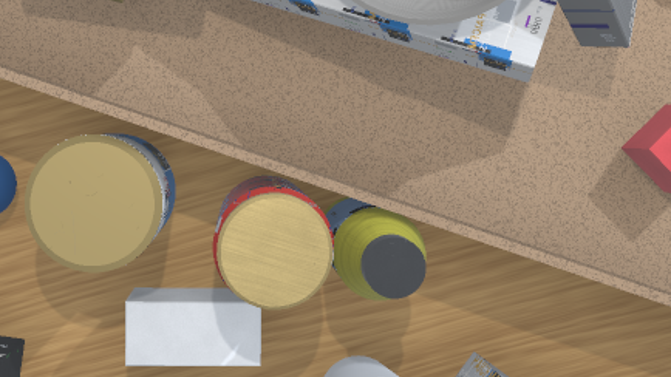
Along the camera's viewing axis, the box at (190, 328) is 546 mm out.
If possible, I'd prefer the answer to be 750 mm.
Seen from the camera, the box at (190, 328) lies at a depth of 546 mm.
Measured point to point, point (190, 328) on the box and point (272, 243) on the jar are 123 mm apart.
